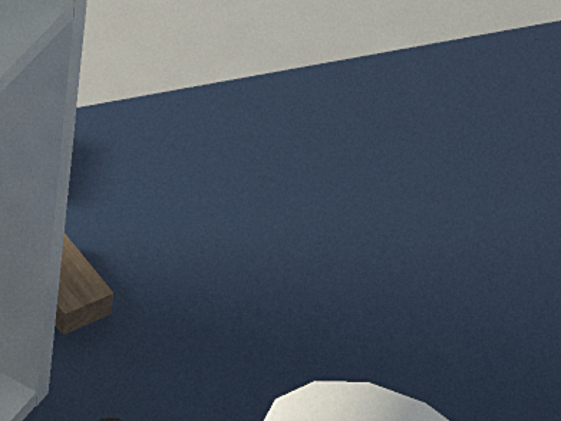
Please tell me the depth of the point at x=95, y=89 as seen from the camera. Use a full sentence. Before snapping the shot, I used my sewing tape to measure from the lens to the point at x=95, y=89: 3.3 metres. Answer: The distance between the lens and the point at x=95, y=89 is 3.3 metres.
